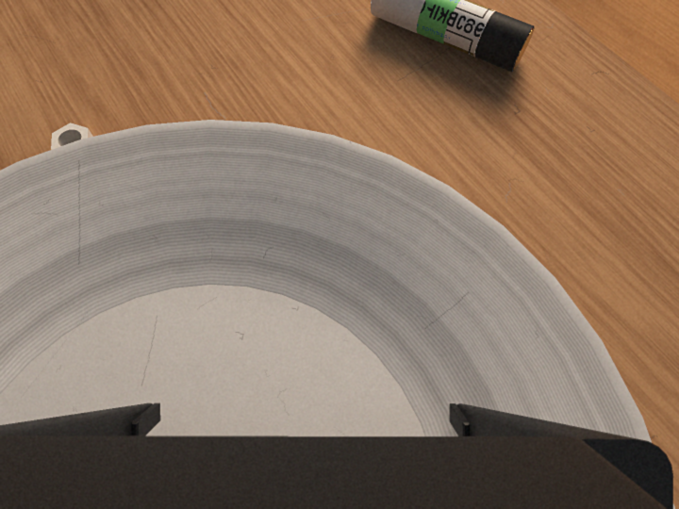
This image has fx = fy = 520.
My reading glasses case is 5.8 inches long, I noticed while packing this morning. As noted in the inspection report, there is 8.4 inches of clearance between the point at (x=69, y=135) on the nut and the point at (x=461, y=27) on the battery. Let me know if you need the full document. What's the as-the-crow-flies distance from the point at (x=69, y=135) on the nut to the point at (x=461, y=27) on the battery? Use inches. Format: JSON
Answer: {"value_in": 8.4}
